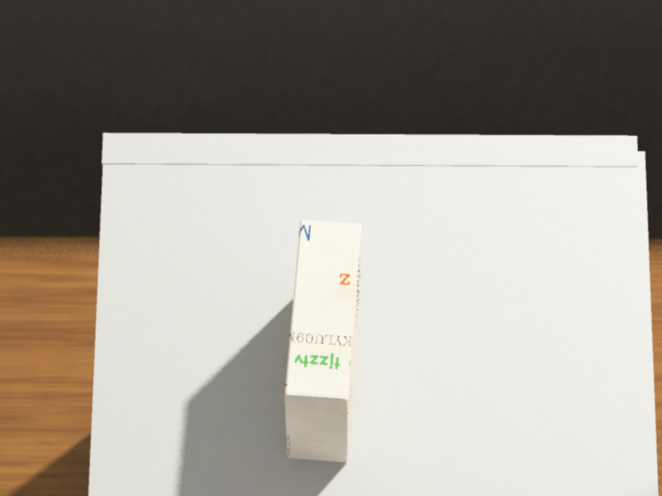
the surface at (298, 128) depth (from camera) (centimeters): 186
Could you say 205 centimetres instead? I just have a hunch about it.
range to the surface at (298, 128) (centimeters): 186
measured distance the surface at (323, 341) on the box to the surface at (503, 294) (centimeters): 13
